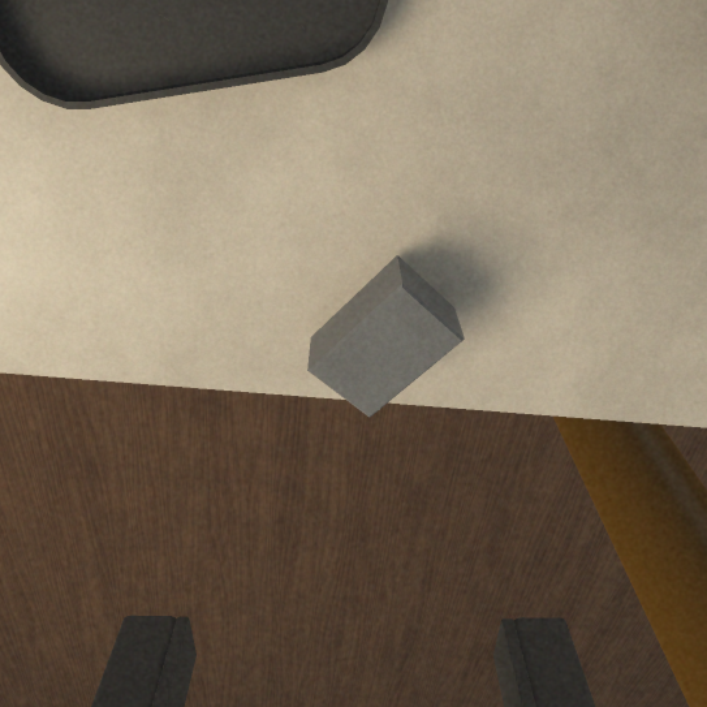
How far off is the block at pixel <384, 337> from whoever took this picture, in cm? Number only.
20.2
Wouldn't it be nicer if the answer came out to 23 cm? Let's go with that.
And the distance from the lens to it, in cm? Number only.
20.2
